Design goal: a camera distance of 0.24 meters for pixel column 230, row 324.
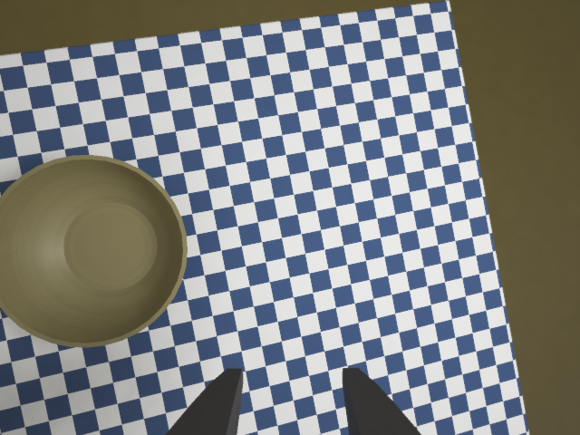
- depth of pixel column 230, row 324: 0.267 meters
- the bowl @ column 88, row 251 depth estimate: 0.25 meters
